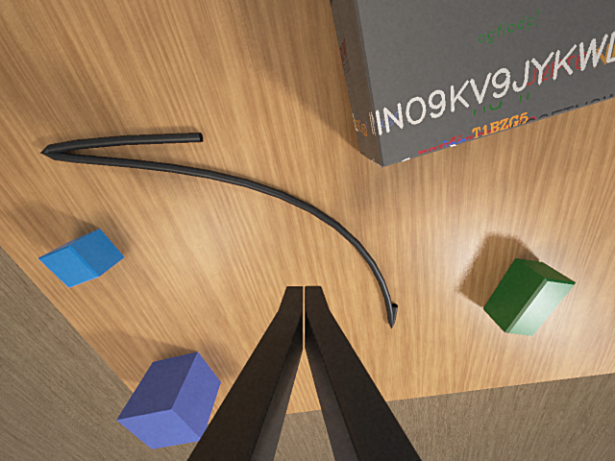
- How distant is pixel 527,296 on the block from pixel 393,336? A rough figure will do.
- 10 cm.
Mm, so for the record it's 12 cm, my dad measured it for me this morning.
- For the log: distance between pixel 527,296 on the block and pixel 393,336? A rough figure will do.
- 12 cm.
